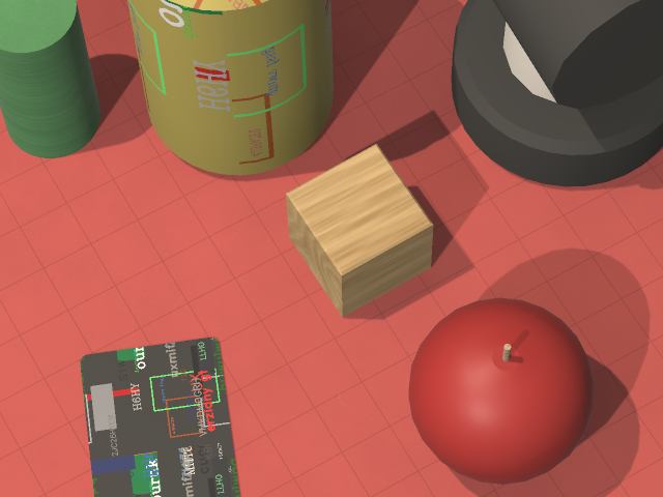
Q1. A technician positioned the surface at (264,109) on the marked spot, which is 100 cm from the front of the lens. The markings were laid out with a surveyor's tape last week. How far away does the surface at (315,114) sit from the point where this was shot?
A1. 103.9 cm

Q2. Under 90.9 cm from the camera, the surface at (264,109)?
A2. no

